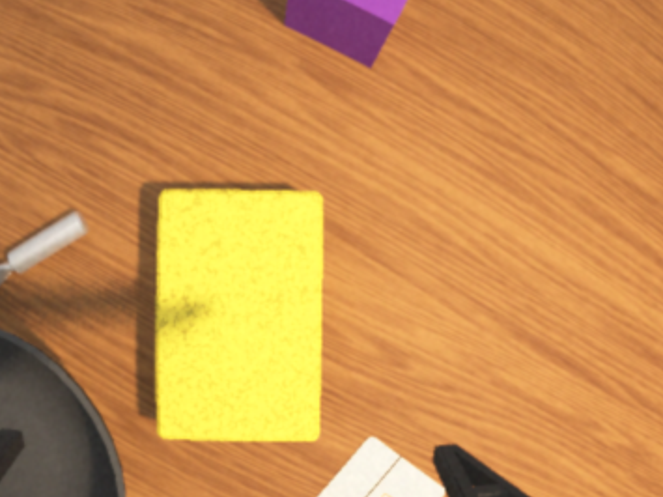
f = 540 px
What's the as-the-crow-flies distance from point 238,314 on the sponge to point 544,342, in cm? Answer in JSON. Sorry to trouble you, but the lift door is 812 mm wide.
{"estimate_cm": 16.3}
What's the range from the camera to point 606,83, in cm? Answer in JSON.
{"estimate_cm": 28.9}
